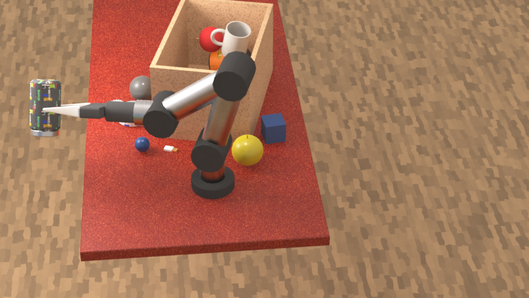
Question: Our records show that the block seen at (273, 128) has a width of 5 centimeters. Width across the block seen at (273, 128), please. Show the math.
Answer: Real size ≈ 5.0 cm, as given
So the width is 5.0 cm.
